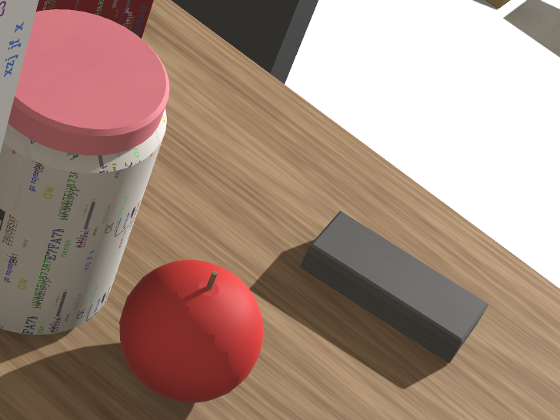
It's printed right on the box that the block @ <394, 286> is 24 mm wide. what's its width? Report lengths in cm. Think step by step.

Actual size ≈ 2.4 cm (from the question)
So the width is 2.4 cm.
